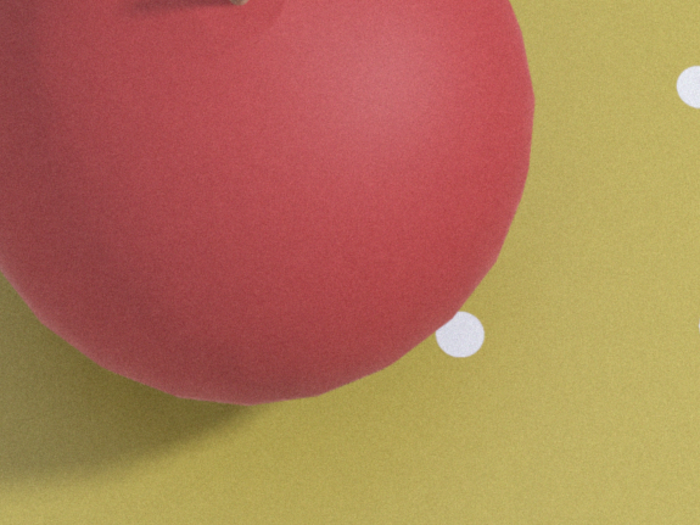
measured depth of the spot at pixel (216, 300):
28 cm
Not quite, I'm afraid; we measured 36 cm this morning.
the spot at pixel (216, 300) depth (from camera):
36 cm
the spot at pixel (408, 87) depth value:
35.8 cm
